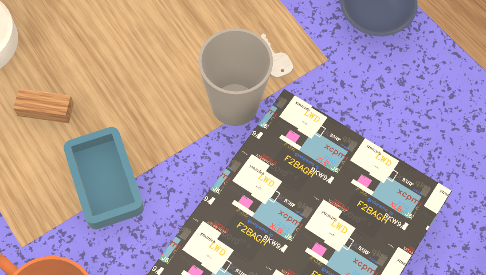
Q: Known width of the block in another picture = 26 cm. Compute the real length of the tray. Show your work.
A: Depth ~ 87.2 cm
Edges: (88, 134), (117, 221)
Size in the image = sqrt((117 - 88)**2 + (221 - 134)**2) = 92 px
Focal length ~ 850 px
True size = depth * size in the image / focal length = 87.2 * 92 / 850 = 9.4 cm
